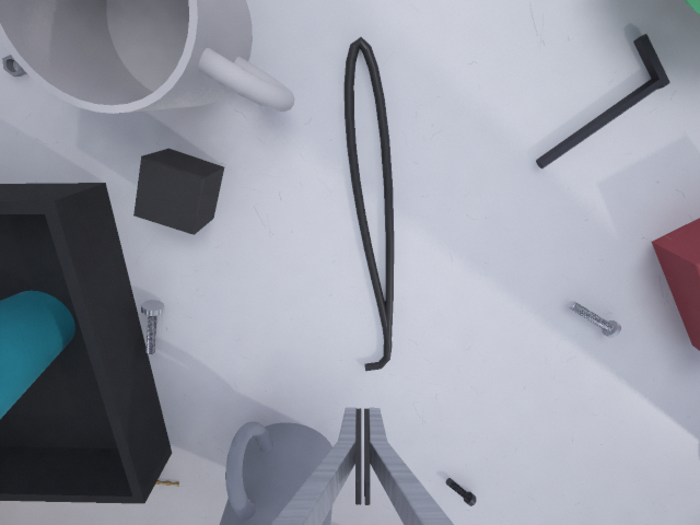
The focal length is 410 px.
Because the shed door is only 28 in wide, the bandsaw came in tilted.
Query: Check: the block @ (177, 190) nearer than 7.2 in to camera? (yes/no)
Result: no
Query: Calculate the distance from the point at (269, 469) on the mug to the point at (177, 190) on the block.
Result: 7.7 in
